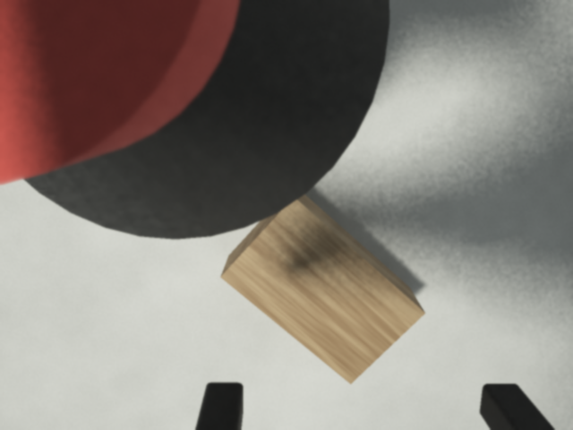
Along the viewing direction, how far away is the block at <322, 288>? 0.17m
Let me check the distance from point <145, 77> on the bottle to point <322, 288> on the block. 0.15m
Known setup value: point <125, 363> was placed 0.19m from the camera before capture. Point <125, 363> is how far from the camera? 0.19m
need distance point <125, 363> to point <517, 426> 0.15m
